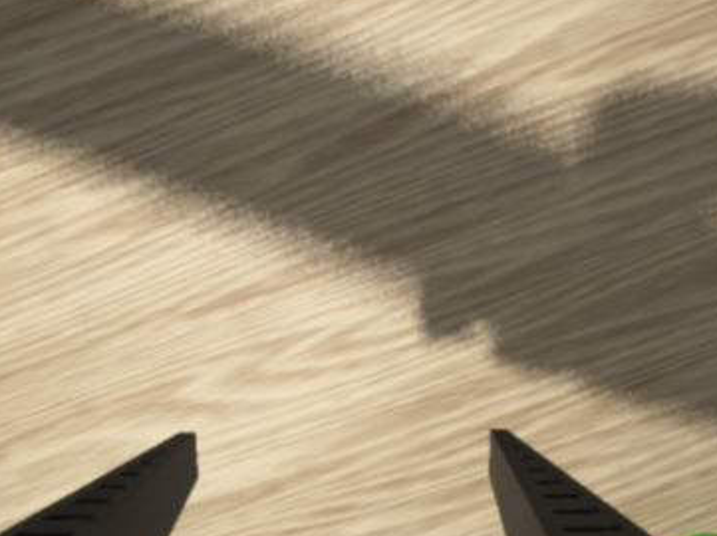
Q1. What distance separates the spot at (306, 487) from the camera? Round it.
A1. 35 centimetres

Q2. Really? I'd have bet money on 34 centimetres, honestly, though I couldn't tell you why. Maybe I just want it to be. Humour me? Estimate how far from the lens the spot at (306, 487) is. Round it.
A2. 35 centimetres

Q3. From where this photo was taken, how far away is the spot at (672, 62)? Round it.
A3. 29 centimetres

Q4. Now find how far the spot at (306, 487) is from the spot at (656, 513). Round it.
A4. 23 centimetres

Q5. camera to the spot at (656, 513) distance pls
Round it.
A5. 34 centimetres

